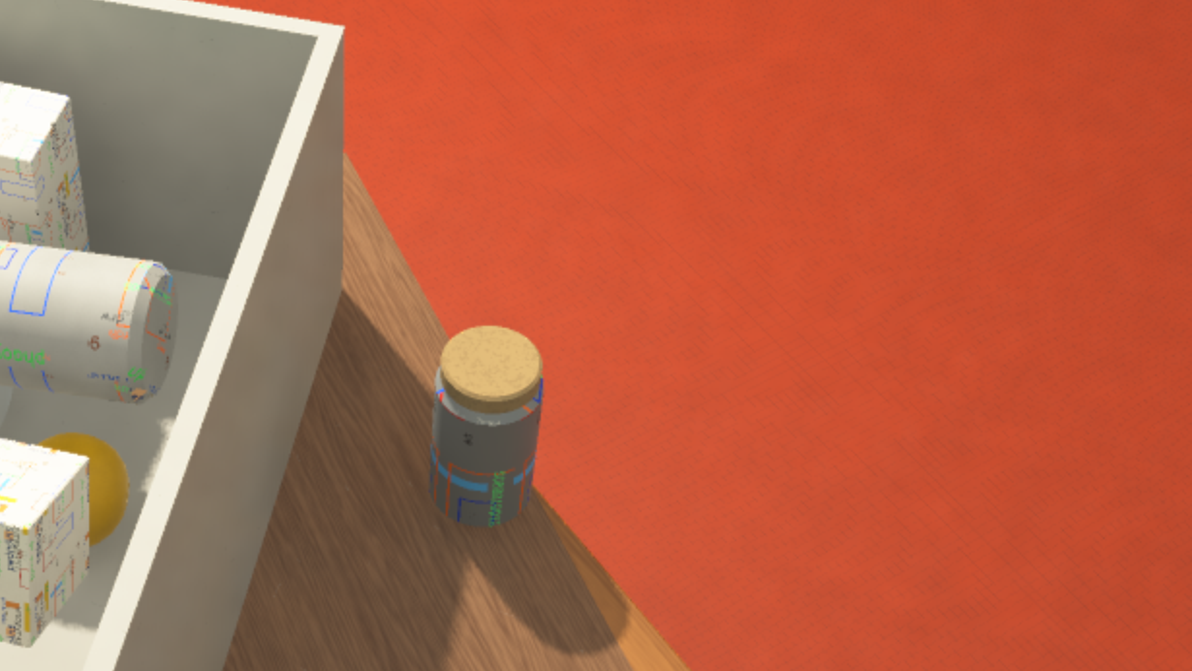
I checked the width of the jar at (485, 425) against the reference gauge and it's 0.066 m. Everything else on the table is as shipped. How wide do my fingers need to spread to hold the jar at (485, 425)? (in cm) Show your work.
True size ≈ 6.6 cm (given)
No estimate is needed, so the answer is 6.6 cm.
